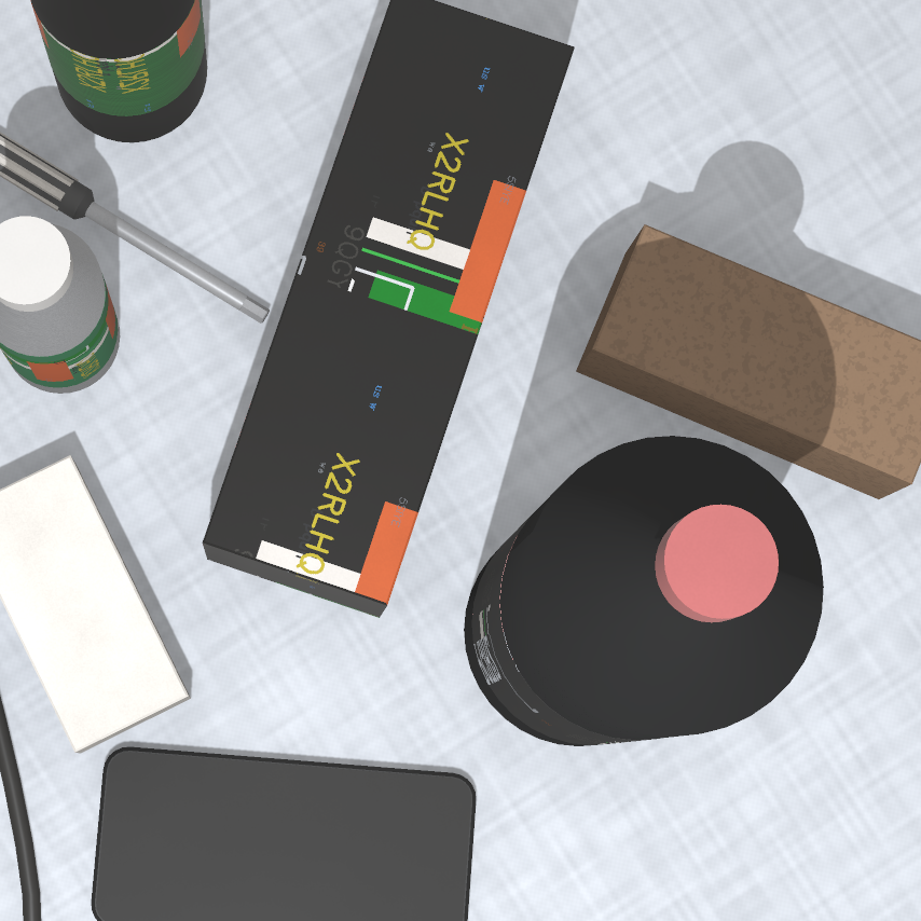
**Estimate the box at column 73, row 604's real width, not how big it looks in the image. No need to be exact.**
The physical width of the box at column 73, row 604 comes out to 5 cm.

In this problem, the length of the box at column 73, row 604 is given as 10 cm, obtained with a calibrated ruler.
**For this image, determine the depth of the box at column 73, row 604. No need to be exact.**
The box at column 73, row 604 sits 91 cm from the camera.

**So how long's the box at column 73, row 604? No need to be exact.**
The span of the box at column 73, row 604 along its longest direction is 10 cm.

